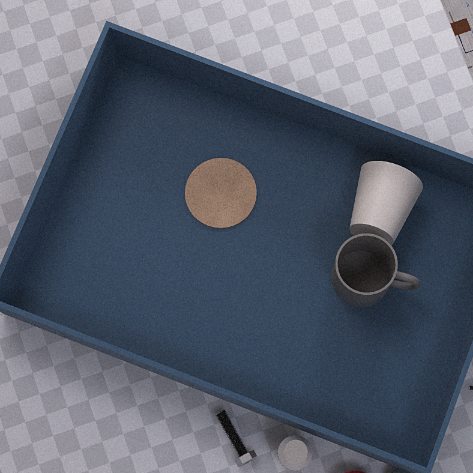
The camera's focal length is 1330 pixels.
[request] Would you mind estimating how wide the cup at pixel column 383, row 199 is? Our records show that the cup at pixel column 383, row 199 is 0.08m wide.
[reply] 0.08m
